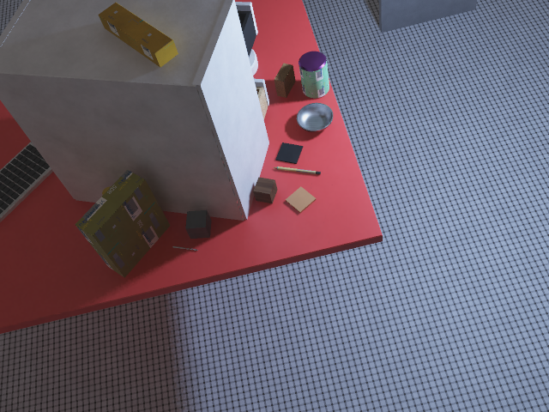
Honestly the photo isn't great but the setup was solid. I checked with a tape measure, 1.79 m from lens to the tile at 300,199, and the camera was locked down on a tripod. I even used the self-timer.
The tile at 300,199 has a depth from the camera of 1.79 m.
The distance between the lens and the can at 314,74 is 1.91 m.
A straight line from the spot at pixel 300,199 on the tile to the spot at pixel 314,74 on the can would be 0.41 m long.
